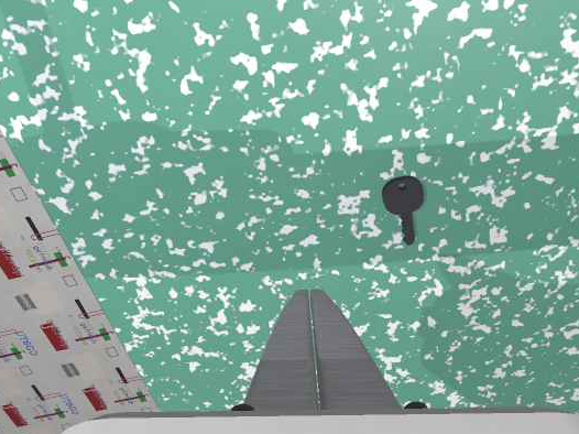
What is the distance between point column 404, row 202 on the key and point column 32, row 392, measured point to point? ~127.4 centimetres
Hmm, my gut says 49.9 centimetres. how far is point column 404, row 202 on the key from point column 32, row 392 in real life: ~127.4 centimetres
